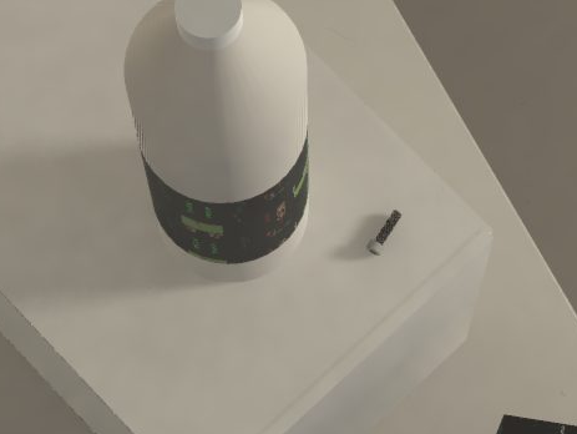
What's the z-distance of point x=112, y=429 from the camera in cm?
It's 151 cm away.
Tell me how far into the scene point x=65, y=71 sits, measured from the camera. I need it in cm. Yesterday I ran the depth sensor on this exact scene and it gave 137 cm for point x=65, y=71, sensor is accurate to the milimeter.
137 cm, as you mentioned.
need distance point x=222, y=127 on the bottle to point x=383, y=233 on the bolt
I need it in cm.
26 cm
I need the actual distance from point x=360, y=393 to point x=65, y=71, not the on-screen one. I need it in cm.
I get 27 cm.
